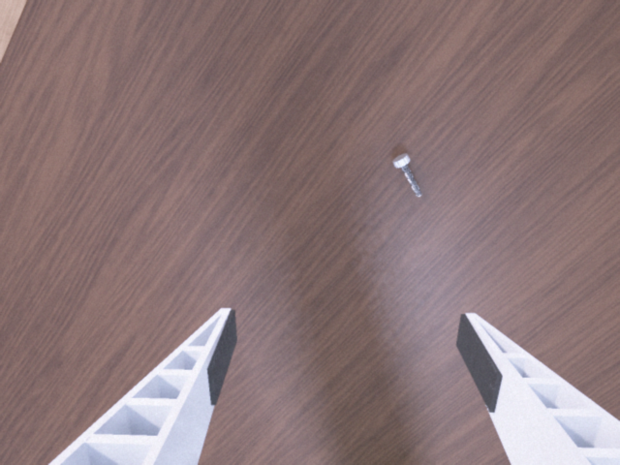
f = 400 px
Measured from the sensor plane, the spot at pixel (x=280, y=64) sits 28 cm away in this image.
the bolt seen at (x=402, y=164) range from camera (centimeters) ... 29.6
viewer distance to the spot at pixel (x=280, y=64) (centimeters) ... 28
